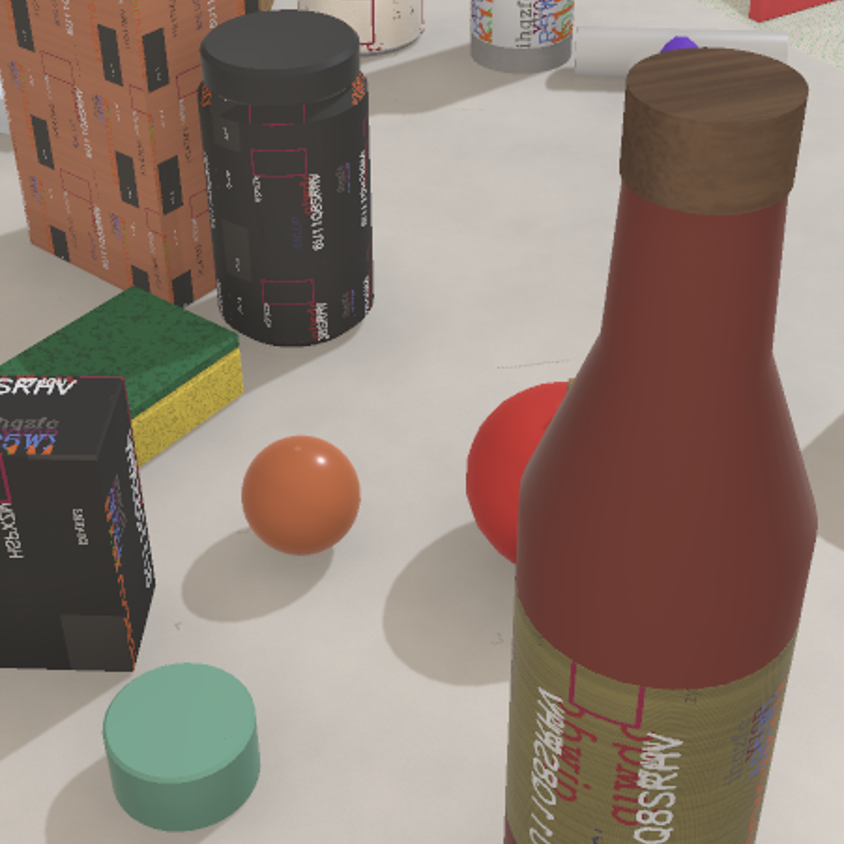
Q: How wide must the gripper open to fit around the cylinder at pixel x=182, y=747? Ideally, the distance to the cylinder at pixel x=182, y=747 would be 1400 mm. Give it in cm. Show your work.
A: Depth ≈ 39.3 cm
Opposite edges: (107, 756), (258, 737)
Size in the image = √((258 − 107)² + (756 − 737)²) = 152 px
Focal length ≈ 1440 px
Physical size = depth × size in the image ÷ focal length = 39.3 × 152 ÷ 1440 = 4.1 cm
